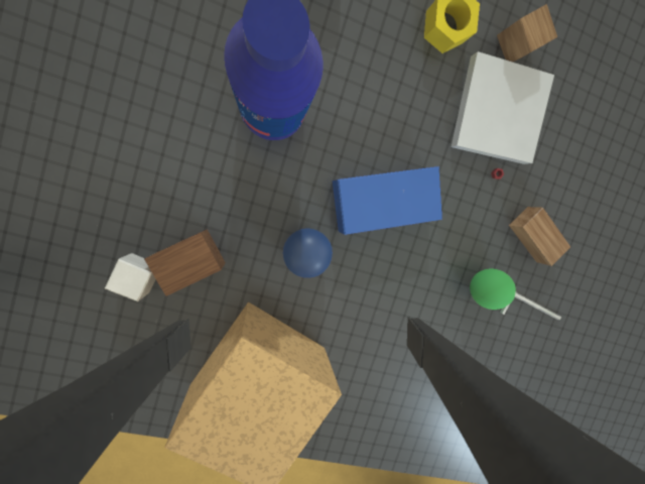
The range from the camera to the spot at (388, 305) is 31.4 cm.
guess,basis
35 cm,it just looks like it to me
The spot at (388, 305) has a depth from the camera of 31.4 cm.
